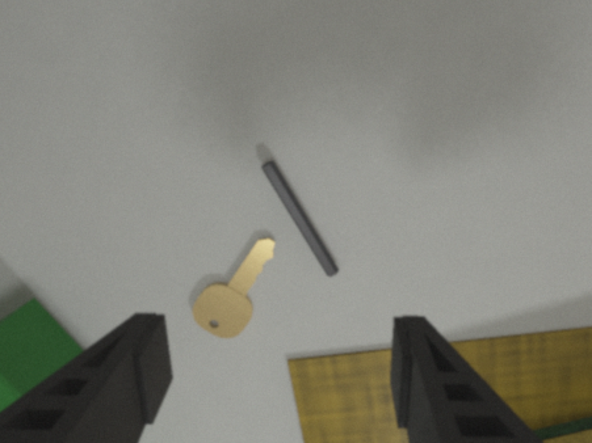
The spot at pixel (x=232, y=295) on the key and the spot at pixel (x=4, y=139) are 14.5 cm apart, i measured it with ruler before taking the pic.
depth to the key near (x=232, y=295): 28.6 cm
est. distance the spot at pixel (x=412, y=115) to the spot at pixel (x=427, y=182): 3.6 cm
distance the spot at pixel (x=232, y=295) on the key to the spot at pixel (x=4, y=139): 14.5 cm
